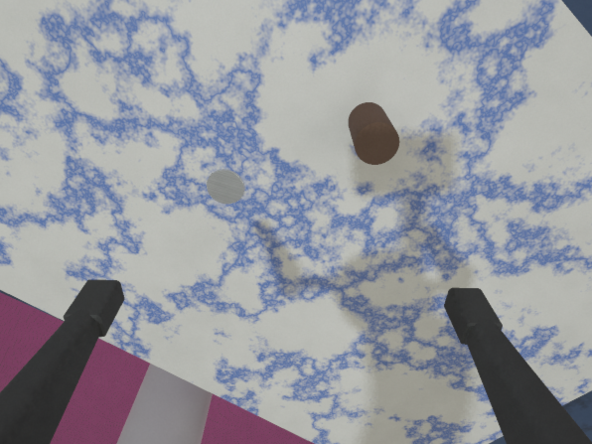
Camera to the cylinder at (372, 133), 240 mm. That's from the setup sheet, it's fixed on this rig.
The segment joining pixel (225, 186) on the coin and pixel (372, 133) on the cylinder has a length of 128 mm.
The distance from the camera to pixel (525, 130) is 285 mm.
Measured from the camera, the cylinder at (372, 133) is 240 mm away.
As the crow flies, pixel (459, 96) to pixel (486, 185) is 76 mm.
